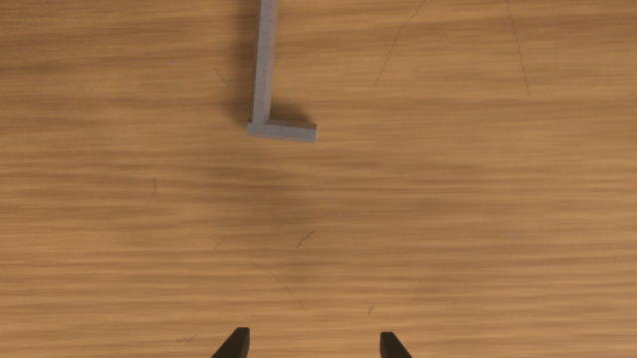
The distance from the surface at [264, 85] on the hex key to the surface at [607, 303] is 11.4 cm.
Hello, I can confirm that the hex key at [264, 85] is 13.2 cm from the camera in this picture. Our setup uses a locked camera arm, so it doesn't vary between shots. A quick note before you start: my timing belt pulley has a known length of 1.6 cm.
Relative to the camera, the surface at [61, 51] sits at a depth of 13.7 cm.
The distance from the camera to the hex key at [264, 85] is 13.2 cm.
